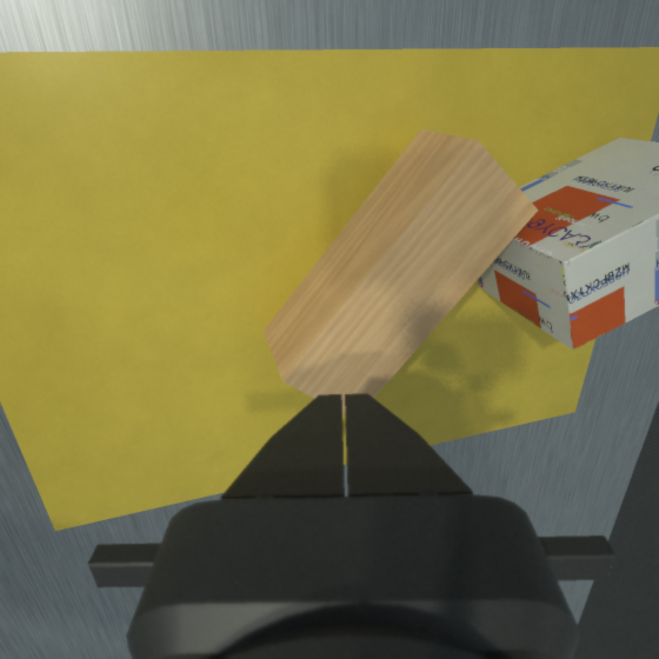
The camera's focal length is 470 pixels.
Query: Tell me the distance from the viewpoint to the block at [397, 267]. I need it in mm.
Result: 233 mm
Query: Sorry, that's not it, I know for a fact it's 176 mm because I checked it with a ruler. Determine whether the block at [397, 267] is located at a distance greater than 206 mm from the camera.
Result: Nope
